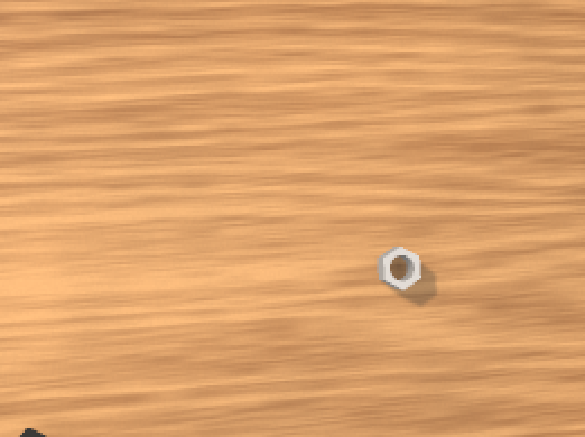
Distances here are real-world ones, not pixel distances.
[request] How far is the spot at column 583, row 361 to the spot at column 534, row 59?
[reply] 8.4 centimeters
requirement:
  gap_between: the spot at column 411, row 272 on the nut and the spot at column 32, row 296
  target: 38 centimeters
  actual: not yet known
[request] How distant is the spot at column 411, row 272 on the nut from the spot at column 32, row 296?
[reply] 9.6 centimeters
